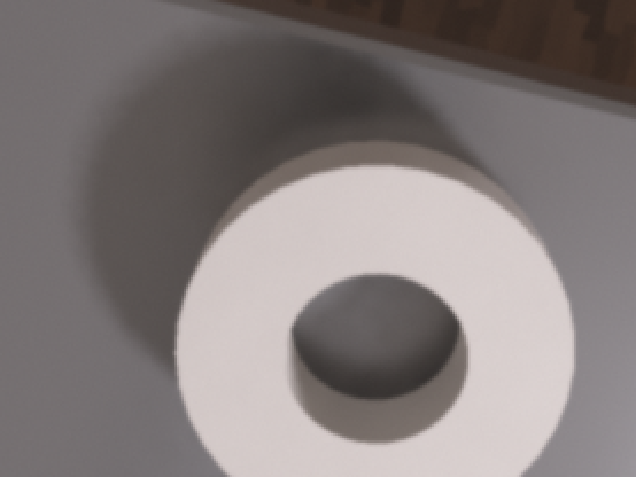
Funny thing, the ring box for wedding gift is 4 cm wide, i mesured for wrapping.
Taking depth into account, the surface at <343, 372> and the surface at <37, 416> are 6 cm apart.
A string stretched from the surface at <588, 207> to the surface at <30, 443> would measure 12 cm.
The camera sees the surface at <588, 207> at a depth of 22 cm.
